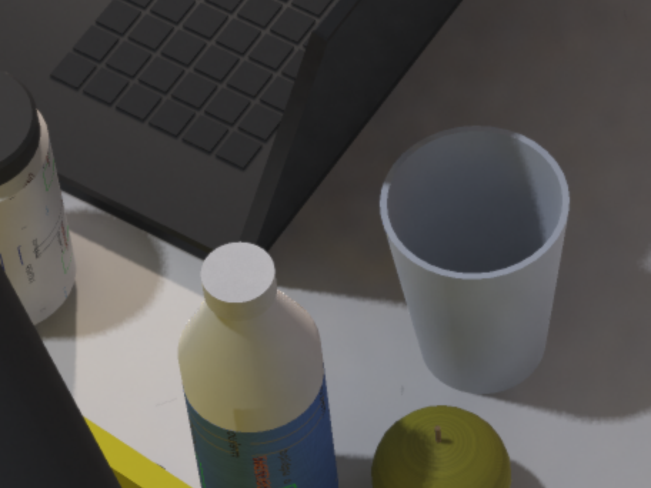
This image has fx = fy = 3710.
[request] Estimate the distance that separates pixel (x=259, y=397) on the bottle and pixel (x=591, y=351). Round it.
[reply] 9 inches.
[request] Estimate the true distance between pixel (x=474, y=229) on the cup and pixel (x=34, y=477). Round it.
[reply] 31 inches.
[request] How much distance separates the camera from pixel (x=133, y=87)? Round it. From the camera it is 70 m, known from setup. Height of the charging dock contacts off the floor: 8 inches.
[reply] It looks closer to 70 inches, so I'd double-check that 70 m.
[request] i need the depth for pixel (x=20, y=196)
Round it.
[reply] 65 inches.
